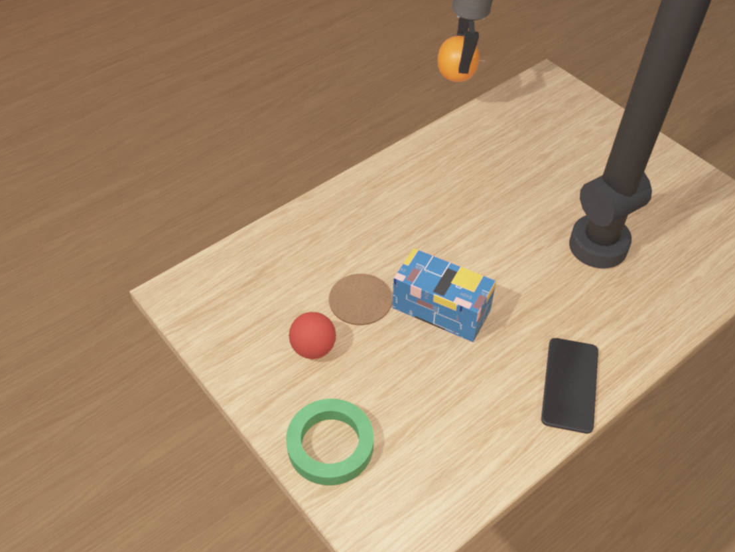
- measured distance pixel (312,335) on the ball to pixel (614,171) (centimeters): 47.8
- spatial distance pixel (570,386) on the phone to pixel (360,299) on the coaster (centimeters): 32.9
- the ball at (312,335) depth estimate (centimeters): 110.8
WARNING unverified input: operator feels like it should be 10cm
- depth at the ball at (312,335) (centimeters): 110.8
